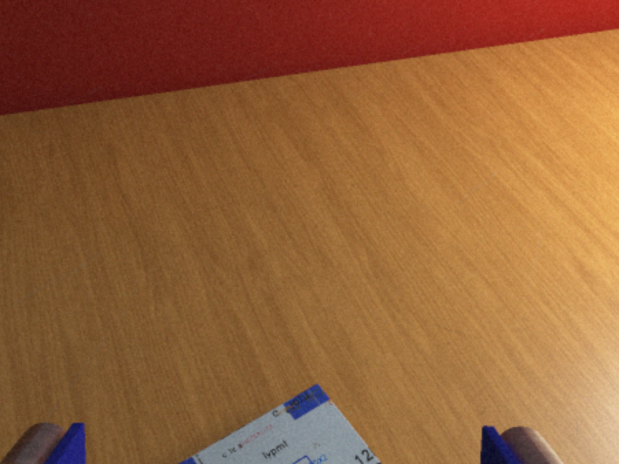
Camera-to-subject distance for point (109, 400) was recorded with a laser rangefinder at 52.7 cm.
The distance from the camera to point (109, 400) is 52.7 cm.
